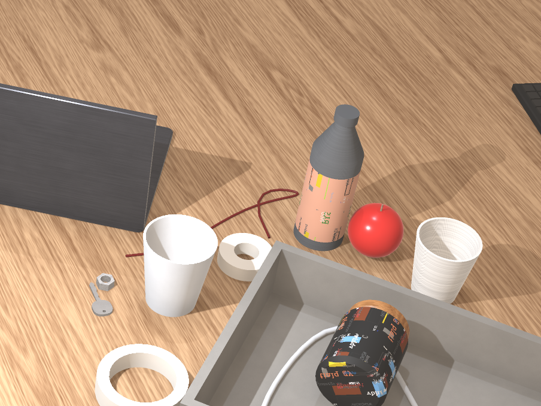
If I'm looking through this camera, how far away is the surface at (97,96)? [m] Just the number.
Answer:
2.07
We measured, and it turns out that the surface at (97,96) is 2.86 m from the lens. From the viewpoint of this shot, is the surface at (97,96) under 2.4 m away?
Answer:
No
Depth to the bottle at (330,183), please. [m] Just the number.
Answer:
2.52
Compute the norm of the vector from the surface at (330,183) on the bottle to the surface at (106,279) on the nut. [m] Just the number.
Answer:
0.41
